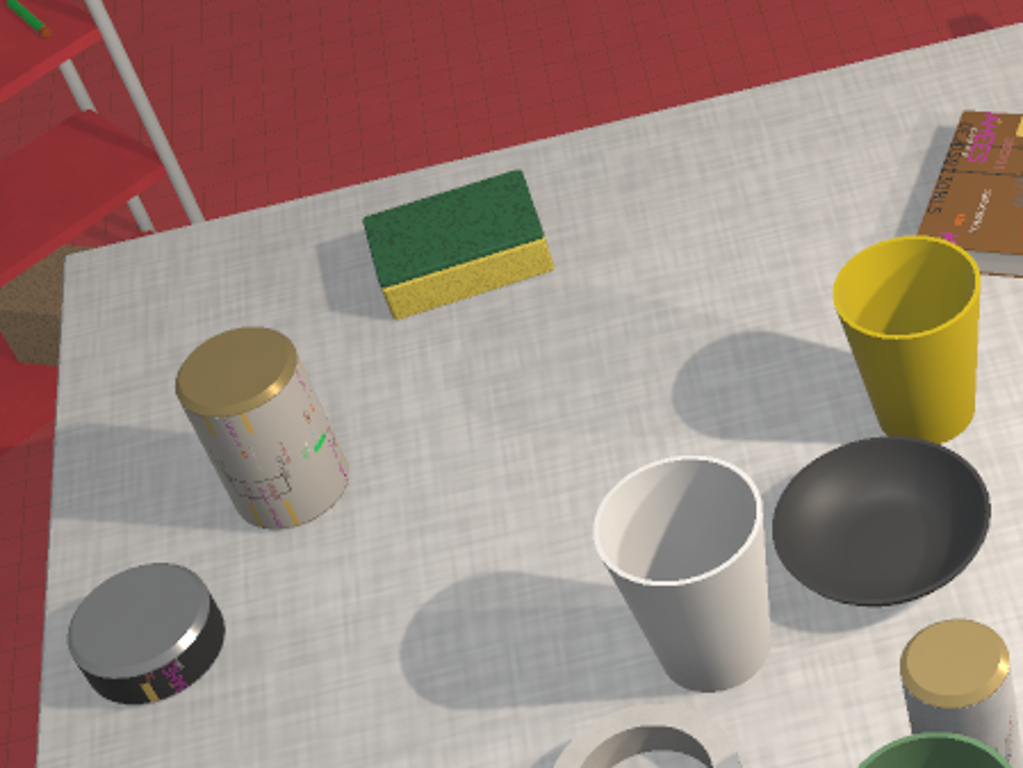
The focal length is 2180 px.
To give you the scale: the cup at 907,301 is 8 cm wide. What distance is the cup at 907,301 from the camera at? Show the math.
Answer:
True size = 8.0 cm, as given
Edges: (846, 335), (976, 341)
Apparent size = √((976 - 846)² + (341 - 335)²) = 130 px
Depth = focal length · true size / apparent size = 2180 · 8.0 / 130 = 134.2 cm
